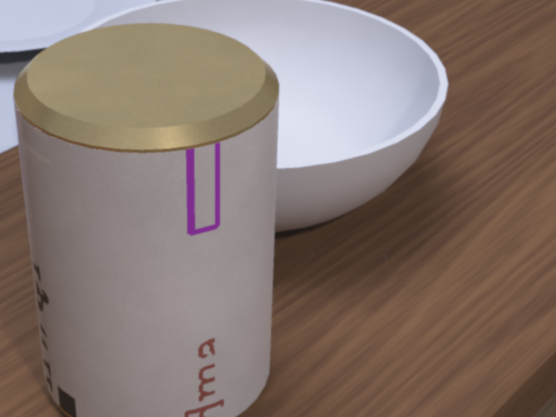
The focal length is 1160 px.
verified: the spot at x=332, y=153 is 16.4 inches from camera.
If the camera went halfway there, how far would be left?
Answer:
8.2 inches
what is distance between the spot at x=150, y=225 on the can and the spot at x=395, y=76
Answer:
Approximately 7.1 inches
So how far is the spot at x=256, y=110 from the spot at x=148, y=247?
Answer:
Approximately 1.5 inches
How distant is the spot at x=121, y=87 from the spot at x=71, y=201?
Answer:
Approximately 1.1 inches
